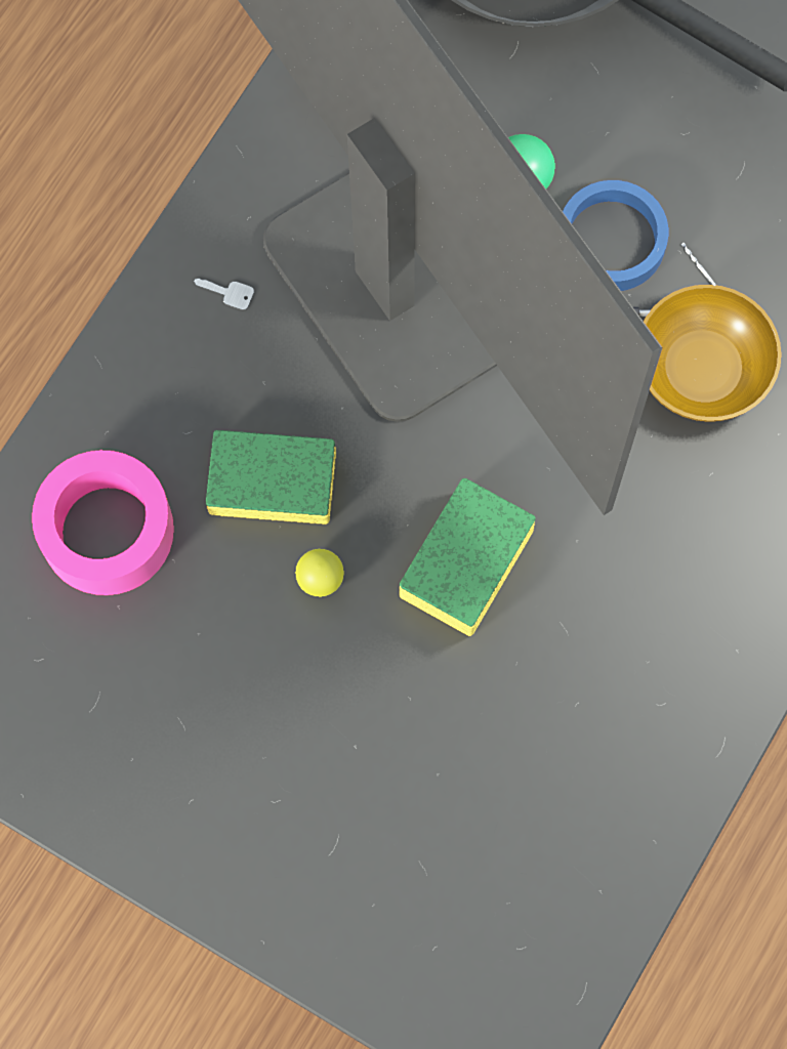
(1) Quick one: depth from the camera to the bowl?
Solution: 1.93 m
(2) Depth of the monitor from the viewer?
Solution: 1.65 m
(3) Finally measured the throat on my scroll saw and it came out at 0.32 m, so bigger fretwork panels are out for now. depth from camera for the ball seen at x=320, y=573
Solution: 1.84 m
